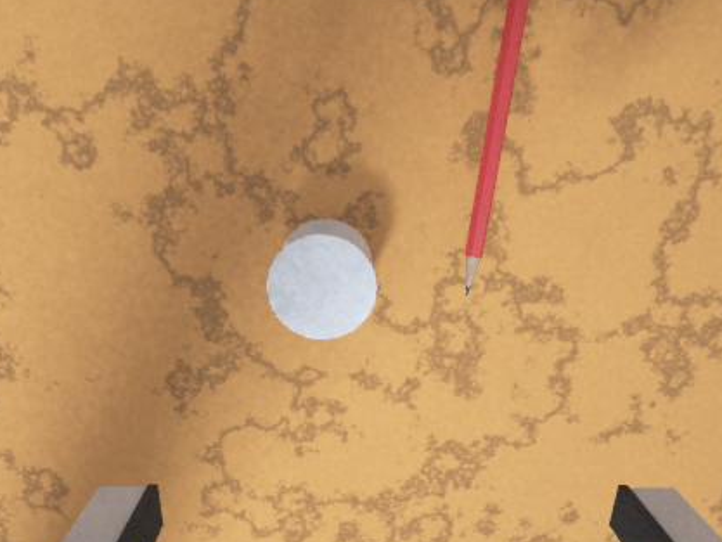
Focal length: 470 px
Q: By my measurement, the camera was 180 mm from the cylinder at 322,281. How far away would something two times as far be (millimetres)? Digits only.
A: 360
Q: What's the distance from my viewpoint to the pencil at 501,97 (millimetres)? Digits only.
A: 194
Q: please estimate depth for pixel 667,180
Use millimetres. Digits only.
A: 213
